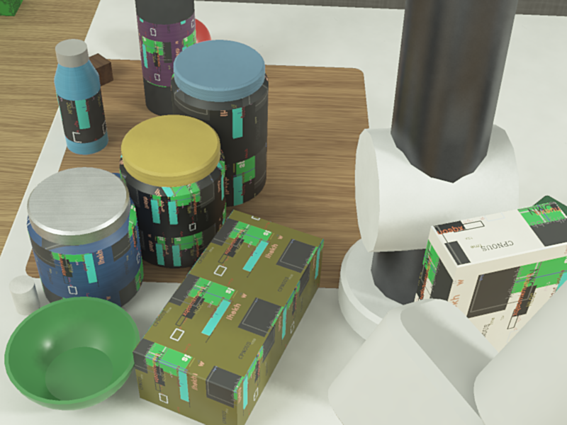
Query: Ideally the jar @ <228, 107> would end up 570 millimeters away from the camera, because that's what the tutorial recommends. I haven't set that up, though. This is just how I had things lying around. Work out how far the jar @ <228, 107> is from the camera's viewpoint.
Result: 693 millimeters
